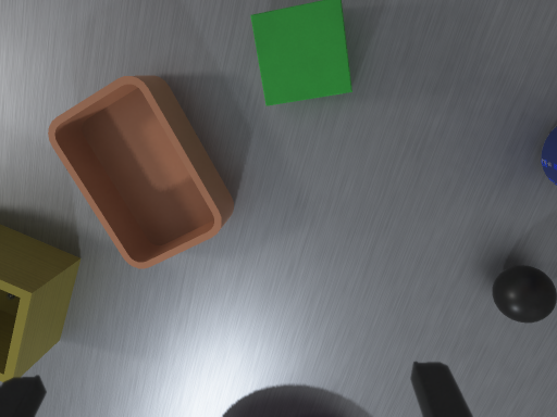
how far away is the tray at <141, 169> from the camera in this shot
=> 34.7 cm
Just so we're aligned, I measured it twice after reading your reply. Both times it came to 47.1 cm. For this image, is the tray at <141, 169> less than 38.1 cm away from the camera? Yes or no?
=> No
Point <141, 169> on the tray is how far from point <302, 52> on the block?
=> 21.7 cm
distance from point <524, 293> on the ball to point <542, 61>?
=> 20.5 cm
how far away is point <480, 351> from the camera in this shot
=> 48.1 cm
